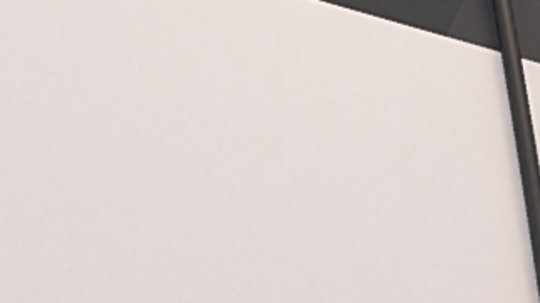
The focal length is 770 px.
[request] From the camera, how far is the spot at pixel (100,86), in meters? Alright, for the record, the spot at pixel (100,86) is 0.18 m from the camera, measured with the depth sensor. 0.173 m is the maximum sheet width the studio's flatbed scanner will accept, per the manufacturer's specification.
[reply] 0.18 m
